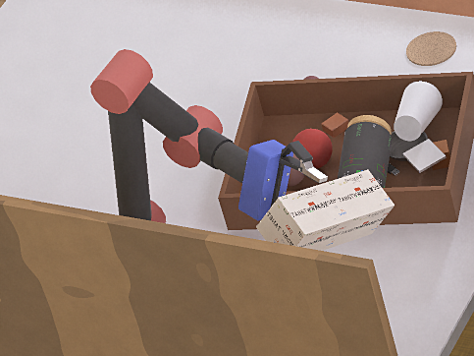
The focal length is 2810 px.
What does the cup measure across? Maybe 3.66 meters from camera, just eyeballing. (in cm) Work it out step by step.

Depth ≈ 480.7 cm
Edges: (401, 100), (429, 121)
Size in pixels = √((429 − 401)² + (121 − 100)²) = 35 px
True size = depth × size in pixels ÷ focal length = 480.7 × 35 ÷ 2810 = 6.0 cm
